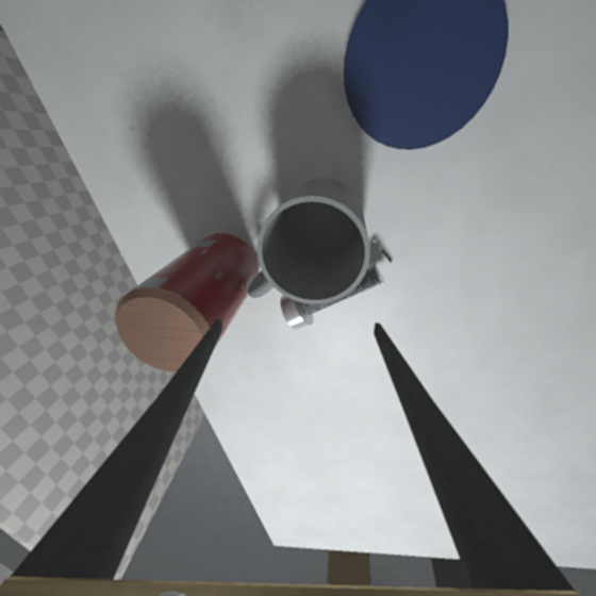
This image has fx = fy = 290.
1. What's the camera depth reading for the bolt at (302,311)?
about 27.2 centimetres
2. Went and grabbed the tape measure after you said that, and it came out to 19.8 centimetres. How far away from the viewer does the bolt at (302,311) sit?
19.8 centimetres
